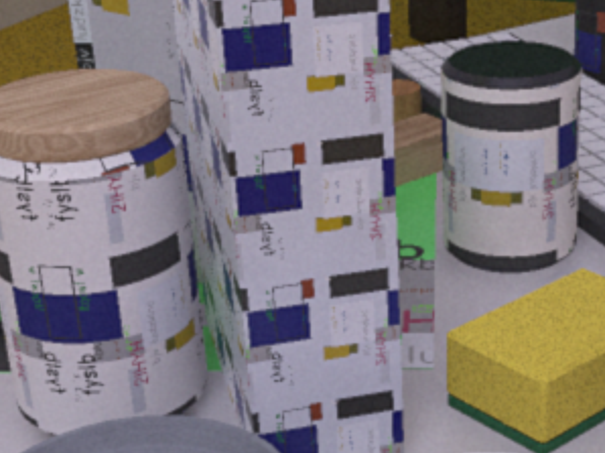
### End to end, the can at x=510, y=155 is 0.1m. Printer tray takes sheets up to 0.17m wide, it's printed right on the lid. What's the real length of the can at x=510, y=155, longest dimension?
No need to estimate: it's 0.1m.

